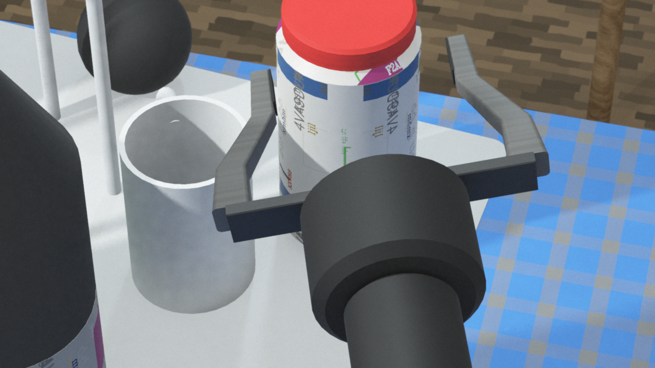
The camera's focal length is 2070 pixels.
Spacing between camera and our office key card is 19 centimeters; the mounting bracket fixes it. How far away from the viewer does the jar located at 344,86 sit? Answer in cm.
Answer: Around 102.6 cm
